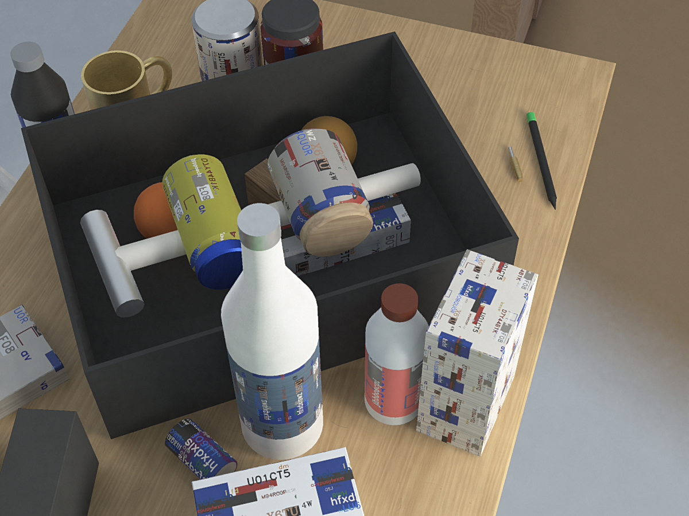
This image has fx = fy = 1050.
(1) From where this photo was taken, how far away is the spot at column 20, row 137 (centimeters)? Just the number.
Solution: 247.3
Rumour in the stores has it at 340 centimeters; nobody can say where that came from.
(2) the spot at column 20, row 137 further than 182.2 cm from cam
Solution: yes
